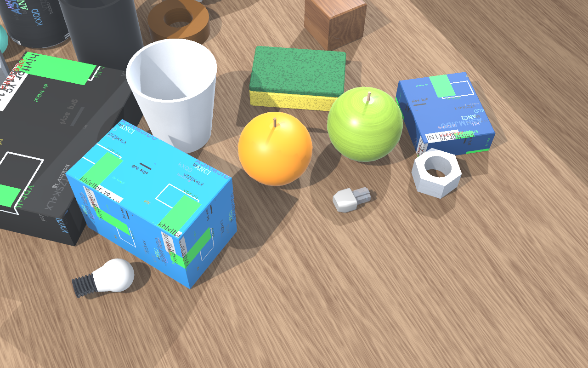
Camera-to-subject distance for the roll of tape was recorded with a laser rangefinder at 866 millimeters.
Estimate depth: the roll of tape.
866 millimeters
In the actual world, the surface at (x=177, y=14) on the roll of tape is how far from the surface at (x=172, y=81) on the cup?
156 millimeters
